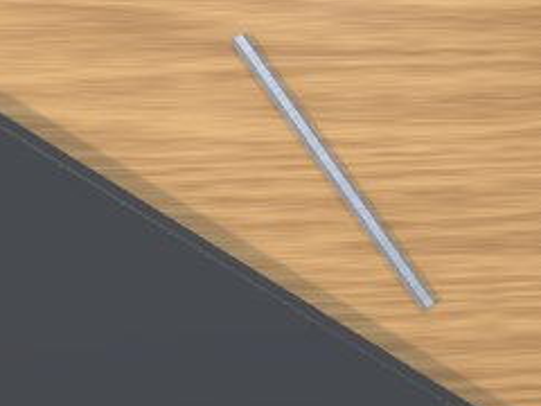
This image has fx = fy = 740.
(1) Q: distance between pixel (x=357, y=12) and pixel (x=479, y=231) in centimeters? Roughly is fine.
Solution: 5 cm
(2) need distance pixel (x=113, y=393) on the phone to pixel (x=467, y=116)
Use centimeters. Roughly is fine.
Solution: 8 cm
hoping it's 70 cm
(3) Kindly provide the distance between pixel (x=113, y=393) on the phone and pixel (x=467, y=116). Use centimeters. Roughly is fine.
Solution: 8 cm
